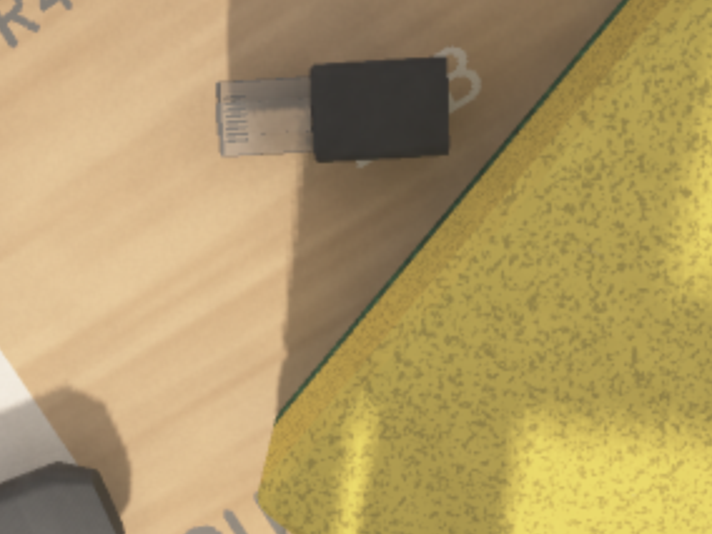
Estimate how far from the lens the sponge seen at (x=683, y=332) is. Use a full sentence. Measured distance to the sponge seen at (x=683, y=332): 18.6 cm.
The z-distance from the camera to the sponge seen at (x=683, y=332) is 18.6 cm.
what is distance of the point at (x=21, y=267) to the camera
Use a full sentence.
Seen from the camera, the point at (x=21, y=267) lies at a depth of 23.5 cm.
